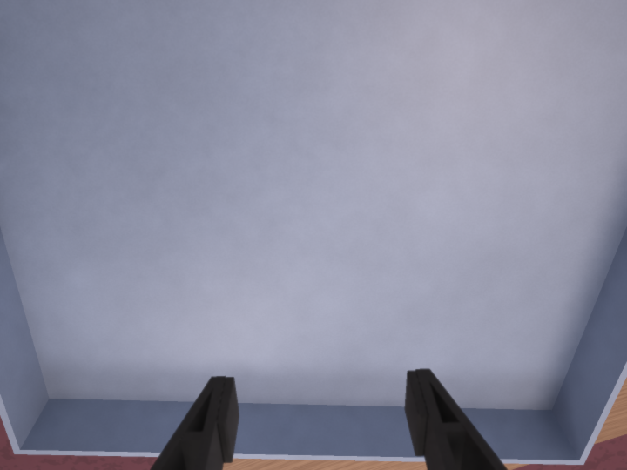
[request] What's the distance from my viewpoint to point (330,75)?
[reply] Roughly 0.199m.
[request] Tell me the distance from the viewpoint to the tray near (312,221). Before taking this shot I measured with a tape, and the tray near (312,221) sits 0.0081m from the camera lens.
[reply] About 0.231m, going by the photo. Is 0.0081m a typo?
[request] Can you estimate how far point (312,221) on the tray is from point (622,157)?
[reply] Just about 0.139m.
